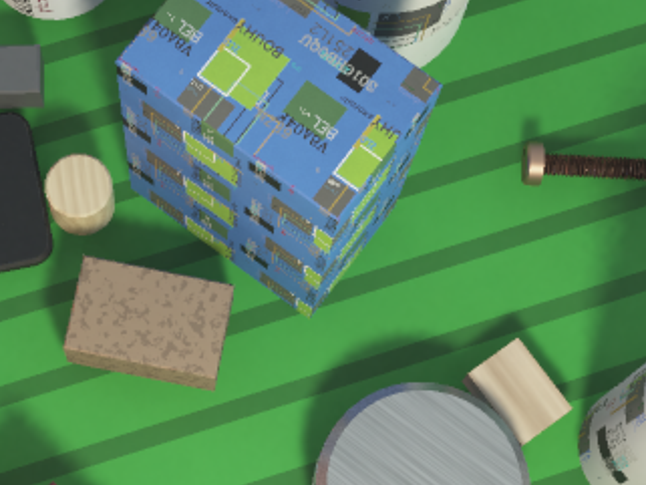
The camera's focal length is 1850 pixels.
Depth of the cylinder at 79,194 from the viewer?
75.4 centimetres

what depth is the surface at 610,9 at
82.3 centimetres

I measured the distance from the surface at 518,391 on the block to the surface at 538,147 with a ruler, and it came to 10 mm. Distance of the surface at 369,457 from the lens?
73.1 centimetres

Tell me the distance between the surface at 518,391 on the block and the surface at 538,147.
10 mm can't be right. It looks like about 10.4 centimetres.

